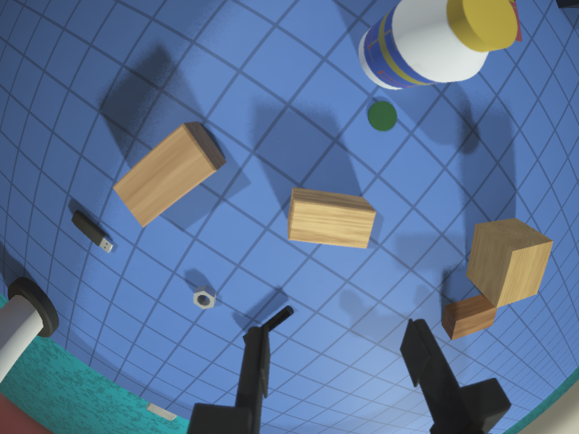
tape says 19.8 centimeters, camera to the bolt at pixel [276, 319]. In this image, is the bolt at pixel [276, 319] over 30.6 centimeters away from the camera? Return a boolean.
false
